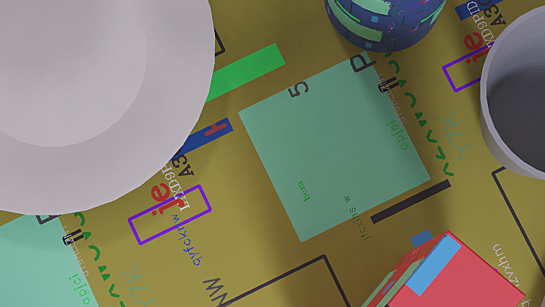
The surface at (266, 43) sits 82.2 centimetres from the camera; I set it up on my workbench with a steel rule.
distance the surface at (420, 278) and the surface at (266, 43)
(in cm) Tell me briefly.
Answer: Straight line: 32.1 centimetres.
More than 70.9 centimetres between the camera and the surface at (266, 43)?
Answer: yes
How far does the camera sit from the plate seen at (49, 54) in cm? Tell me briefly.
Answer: 82.1 centimetres.
